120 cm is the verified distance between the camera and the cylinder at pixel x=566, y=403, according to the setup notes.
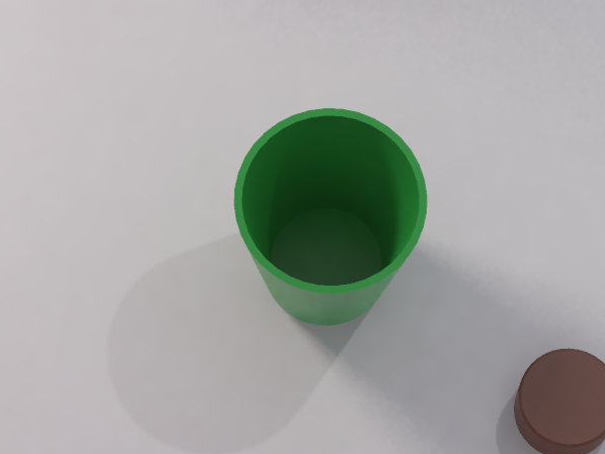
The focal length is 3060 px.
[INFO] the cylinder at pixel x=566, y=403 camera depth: 120 cm
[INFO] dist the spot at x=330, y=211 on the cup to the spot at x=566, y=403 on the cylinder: 13 cm
